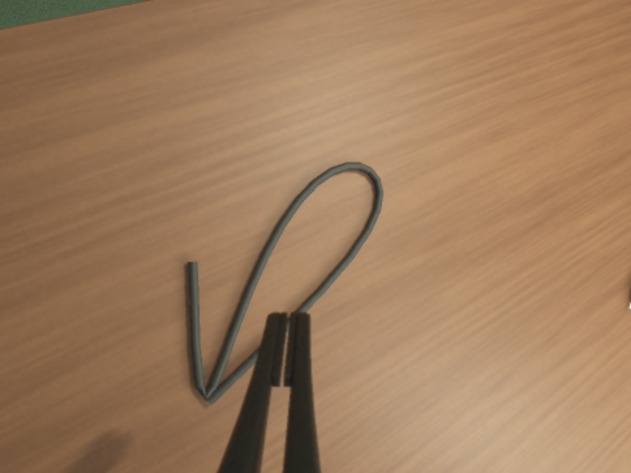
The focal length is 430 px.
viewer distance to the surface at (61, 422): 20.6cm
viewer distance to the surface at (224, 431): 23.3cm
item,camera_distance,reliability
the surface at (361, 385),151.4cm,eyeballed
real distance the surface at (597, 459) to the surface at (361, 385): 22.6cm
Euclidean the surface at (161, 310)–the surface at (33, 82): 13cm
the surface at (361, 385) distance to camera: 26.6cm
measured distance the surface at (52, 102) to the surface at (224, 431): 19.4cm
